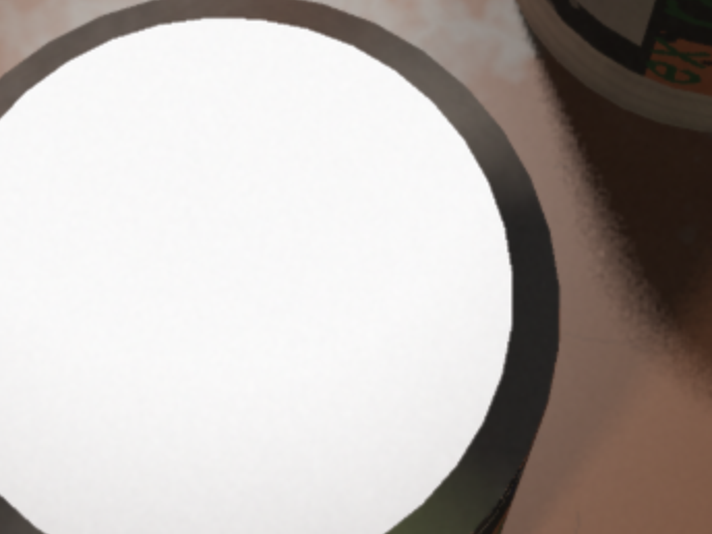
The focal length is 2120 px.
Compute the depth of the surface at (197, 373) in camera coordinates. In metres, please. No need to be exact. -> About 0.16 m from the camera.
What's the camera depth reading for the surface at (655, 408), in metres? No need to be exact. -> I'd say 0.3 m.
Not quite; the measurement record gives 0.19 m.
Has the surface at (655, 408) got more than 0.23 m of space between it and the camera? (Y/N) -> N
